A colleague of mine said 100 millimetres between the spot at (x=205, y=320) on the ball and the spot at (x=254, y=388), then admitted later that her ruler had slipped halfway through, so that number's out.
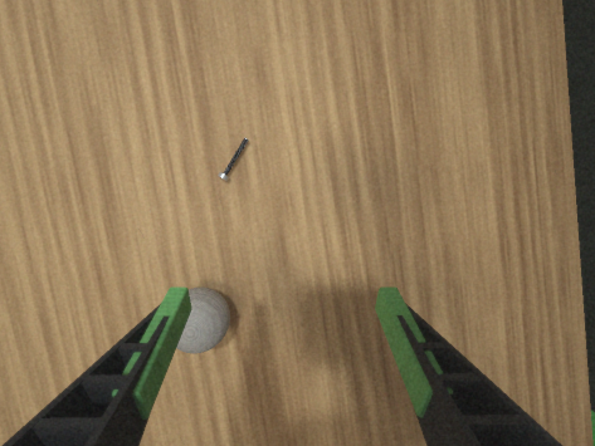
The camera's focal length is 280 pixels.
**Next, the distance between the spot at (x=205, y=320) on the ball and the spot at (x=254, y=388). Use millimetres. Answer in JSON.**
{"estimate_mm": 82}

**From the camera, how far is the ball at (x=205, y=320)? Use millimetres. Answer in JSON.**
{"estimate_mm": 159}

